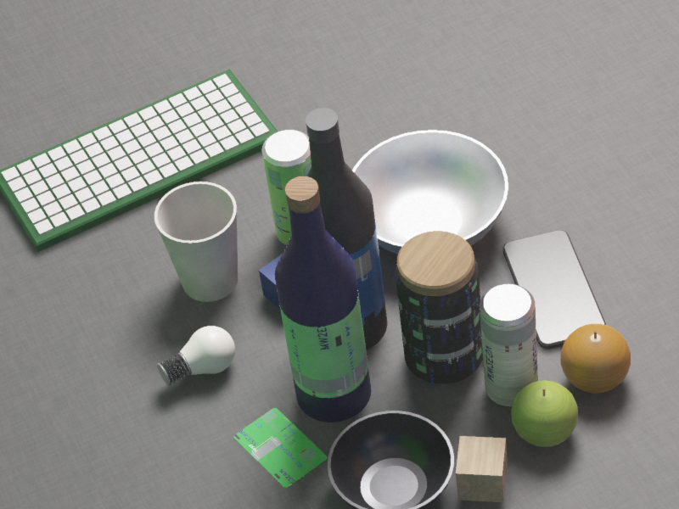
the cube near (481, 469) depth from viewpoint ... 1.96 m
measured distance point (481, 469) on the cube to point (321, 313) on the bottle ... 0.21 m
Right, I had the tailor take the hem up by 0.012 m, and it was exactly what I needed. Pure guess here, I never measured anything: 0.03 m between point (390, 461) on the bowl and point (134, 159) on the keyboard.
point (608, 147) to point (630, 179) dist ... 0.05 m
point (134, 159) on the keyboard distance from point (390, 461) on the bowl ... 0.51 m
